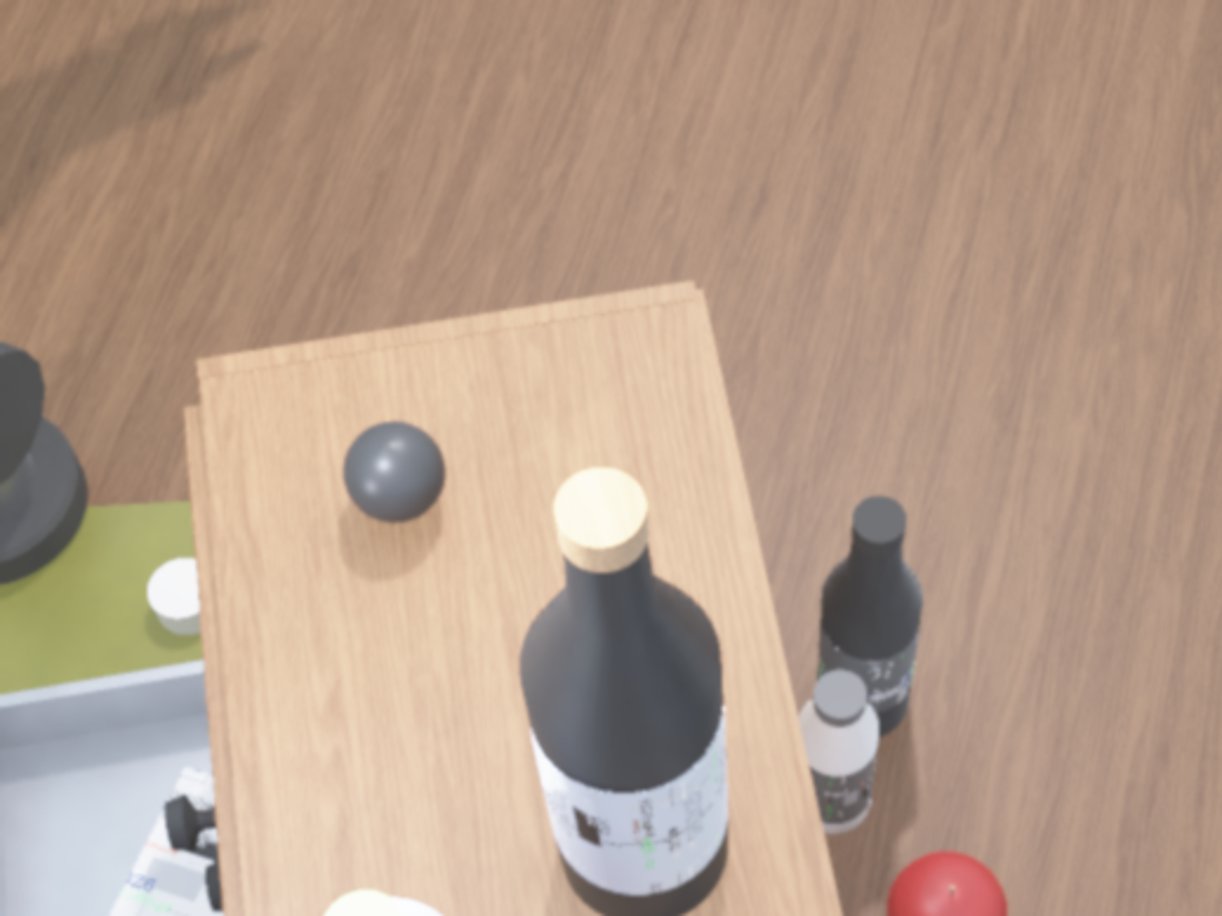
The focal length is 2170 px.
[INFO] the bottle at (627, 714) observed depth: 78.1 cm.
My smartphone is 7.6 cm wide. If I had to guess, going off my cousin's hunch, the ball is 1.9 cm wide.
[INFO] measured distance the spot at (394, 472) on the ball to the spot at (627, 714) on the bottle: 28.2 cm.
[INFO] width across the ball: 4.6 cm.
